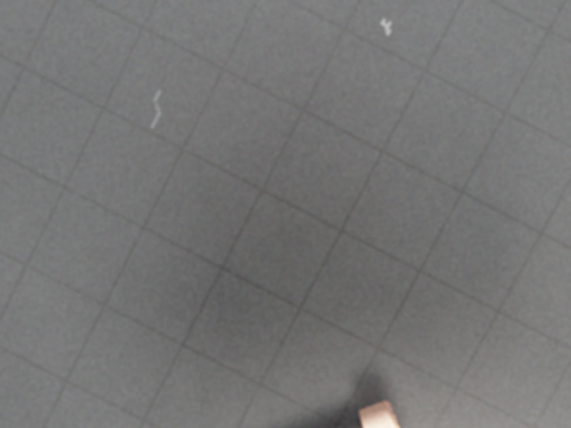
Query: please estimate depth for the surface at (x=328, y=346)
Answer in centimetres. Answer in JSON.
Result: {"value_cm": 16.3}
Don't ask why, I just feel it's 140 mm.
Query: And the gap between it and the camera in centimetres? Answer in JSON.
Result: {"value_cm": 16.3}
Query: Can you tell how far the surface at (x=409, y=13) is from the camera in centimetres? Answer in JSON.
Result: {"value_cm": 15.8}
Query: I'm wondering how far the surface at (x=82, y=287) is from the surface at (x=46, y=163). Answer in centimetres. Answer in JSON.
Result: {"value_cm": 2.4}
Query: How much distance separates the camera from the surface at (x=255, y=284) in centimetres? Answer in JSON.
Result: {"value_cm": 16.2}
